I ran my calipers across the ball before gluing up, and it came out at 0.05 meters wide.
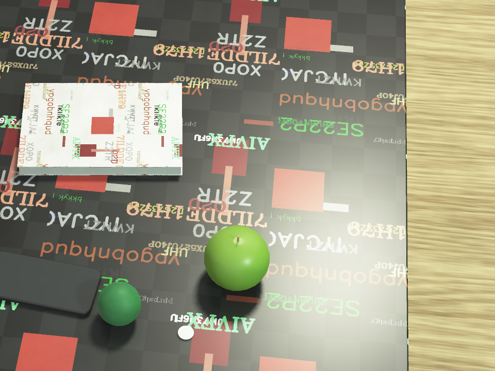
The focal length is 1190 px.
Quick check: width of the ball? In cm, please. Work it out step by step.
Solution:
Physical span = 5.0 cm, as given
There's nothing to calculate: the width is 5.0 cm.
